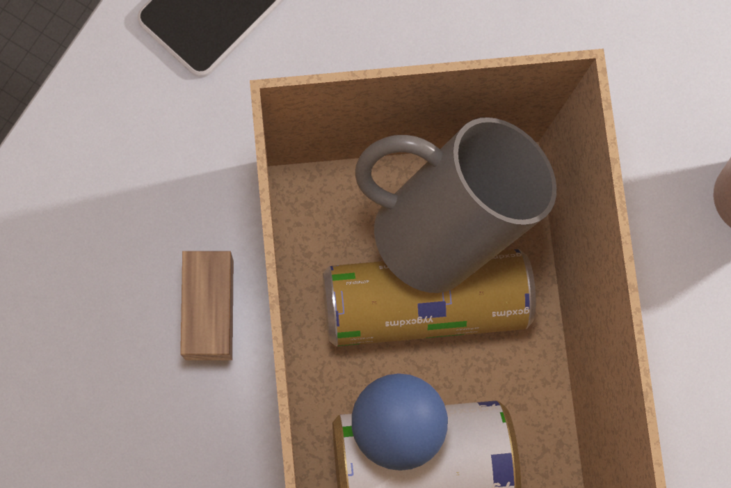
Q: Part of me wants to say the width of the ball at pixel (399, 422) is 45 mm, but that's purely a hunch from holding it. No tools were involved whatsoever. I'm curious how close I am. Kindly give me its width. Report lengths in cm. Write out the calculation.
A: Distance from the camera: about 70.3 cm
Endpoints: (365, 455), (433, 388)
Size in the image = sqrt((433 - 365)^2 + (455 - 388)^2) = 95 px
Focal length: about 1220 px
Physical size = distance from the camera * size in the image / focal length = 70.3 * 95 / 1220 = 5.5 cm
